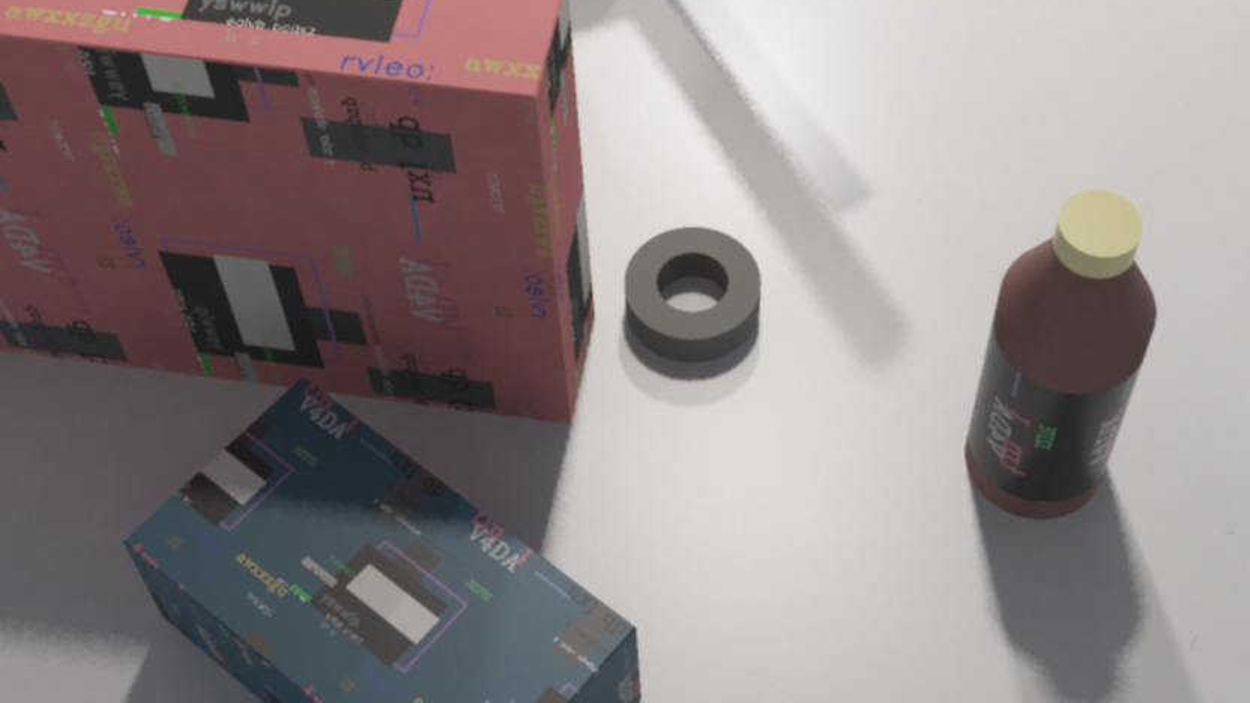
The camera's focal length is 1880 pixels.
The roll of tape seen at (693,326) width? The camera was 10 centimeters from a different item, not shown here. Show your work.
Depth: about 82.9 cm
Opposite edges: (625, 295), (759, 295)
Apparent span = 759 - 625 = 134 px
Physical span = depth * apparent span / focal length = 82.9 * 134 / 1880 = 5.9 cm
